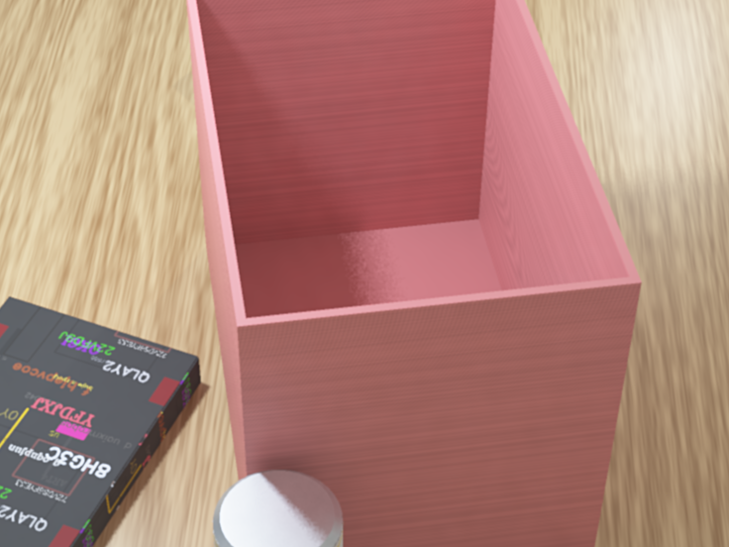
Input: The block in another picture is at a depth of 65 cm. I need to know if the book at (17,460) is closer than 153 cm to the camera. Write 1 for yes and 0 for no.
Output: 1
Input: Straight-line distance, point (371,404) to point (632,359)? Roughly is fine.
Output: That's roughly 29 cm.
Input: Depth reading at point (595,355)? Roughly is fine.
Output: That's 83 cm.
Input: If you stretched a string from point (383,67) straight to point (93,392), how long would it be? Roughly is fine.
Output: Roughly 28 cm.
